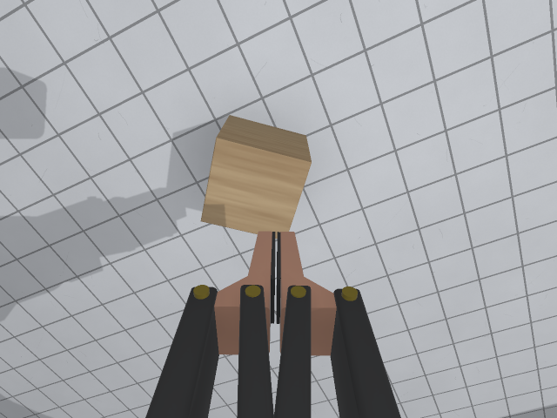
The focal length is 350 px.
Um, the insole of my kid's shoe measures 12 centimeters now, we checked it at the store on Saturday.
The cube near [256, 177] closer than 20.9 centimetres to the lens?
Yes.

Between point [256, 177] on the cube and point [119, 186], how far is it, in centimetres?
11.1 centimetres.

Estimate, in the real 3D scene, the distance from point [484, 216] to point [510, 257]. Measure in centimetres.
4.5 centimetres.

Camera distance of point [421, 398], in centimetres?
33.5 centimetres.

